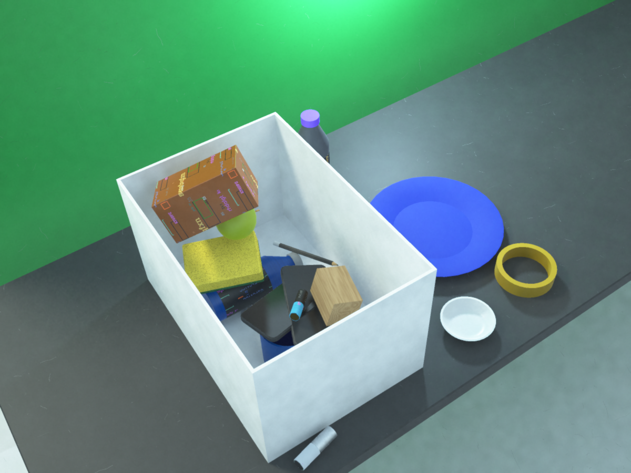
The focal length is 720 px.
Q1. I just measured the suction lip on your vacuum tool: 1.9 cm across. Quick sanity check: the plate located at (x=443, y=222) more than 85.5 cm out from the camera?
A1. Yes.

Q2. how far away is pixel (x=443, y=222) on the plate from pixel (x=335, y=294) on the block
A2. Roughly 34.6 cm.

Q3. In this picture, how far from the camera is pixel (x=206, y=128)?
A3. Roughly 139.2 cm.

